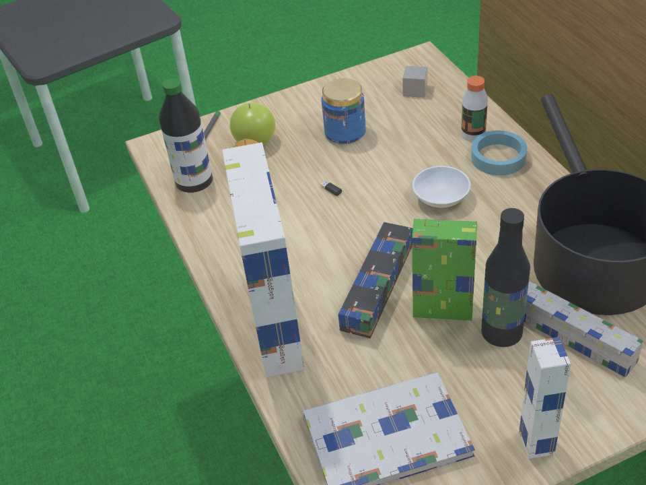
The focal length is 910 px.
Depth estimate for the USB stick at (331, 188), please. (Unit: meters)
1.58 meters.
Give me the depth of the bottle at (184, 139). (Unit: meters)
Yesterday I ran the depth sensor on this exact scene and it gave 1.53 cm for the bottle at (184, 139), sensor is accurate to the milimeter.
About 1.53 meters, going by the photo. Is 1.53 cm a typo?
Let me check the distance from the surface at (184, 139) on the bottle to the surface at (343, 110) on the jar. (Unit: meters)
Around 0.29 meters.
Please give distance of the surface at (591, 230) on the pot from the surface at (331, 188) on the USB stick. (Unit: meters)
It's about 0.44 meters.
